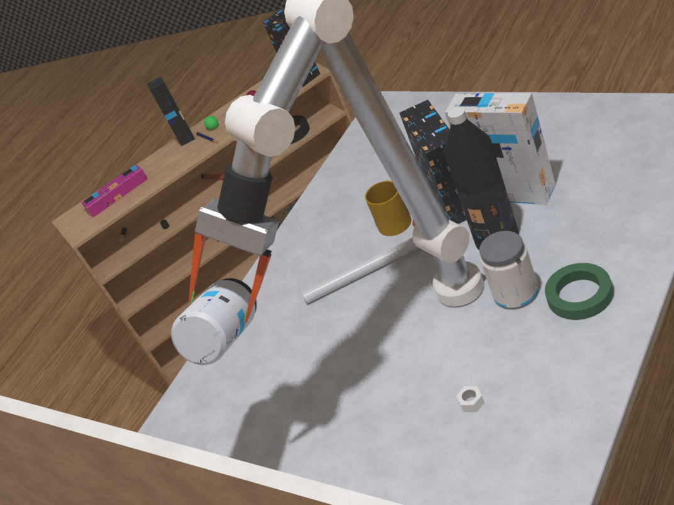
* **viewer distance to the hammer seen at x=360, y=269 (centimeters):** 196.7
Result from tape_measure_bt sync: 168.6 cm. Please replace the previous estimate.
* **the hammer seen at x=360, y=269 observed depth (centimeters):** 168.6
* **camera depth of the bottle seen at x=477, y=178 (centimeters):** 152.5
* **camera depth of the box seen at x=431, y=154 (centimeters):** 161.3
